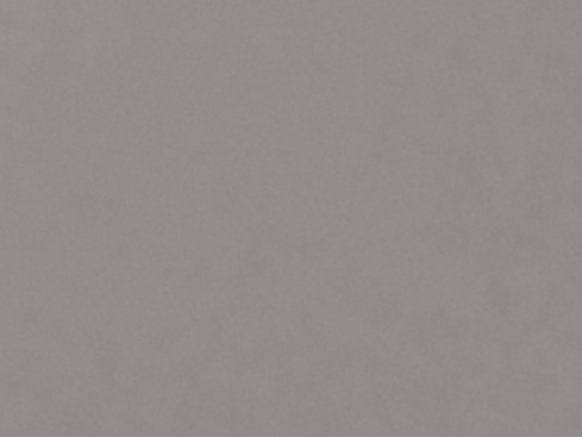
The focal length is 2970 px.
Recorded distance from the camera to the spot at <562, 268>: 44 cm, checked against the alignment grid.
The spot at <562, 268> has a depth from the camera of 44 cm.
